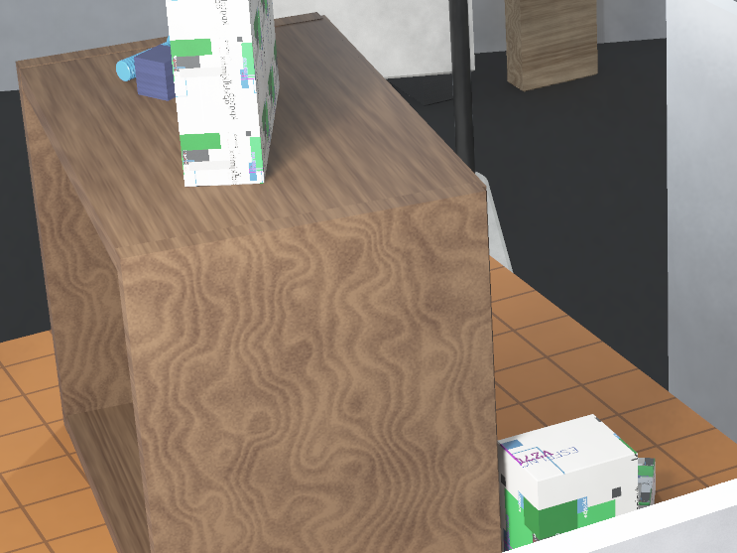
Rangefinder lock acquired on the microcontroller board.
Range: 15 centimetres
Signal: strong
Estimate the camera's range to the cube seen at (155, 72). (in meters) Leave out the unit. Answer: 1.65
